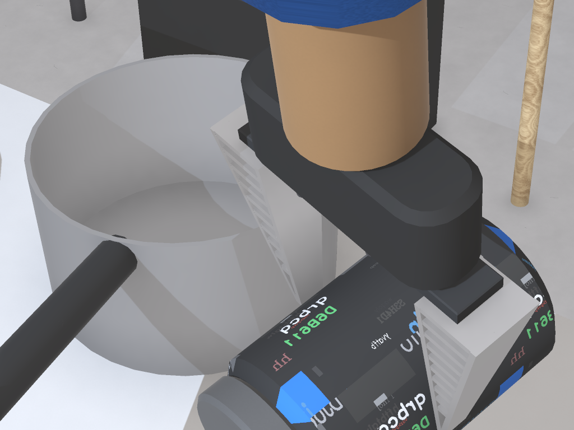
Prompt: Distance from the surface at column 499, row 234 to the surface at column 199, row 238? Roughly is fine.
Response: About 31 centimeters, straight-line.

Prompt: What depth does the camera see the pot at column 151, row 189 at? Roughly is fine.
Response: I'd estimate 84 centimeters.

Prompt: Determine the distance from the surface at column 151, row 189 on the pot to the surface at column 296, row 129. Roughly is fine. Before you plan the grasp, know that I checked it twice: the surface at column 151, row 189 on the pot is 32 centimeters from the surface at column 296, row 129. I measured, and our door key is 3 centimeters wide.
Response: No need to estimate: it's 32 centimeters.

